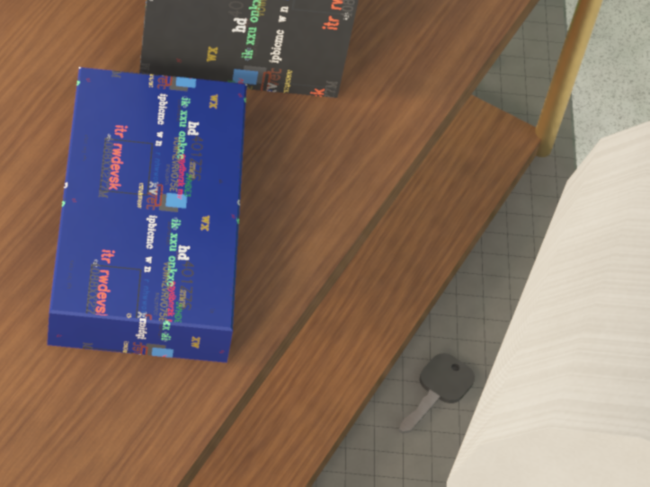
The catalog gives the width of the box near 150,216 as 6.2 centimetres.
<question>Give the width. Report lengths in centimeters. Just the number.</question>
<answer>6.2</answer>
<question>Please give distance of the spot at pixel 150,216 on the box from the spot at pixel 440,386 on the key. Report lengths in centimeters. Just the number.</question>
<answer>28.3</answer>
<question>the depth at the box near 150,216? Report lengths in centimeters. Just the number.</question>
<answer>76.5</answer>
